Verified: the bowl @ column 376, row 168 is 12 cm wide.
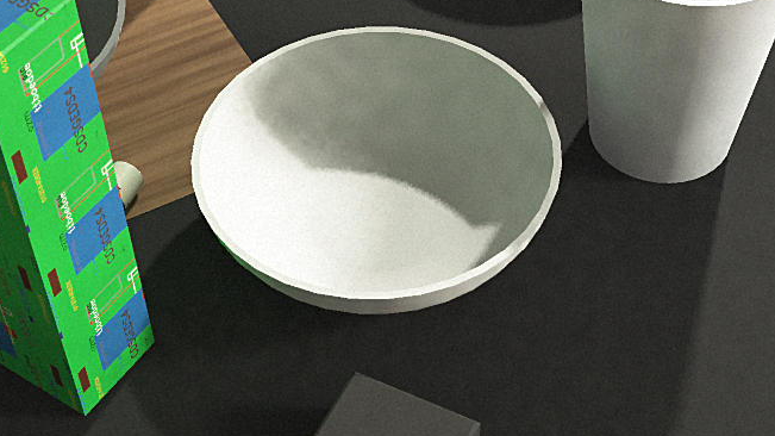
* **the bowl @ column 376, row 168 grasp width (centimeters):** 12
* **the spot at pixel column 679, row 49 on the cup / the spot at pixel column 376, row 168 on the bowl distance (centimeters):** 12
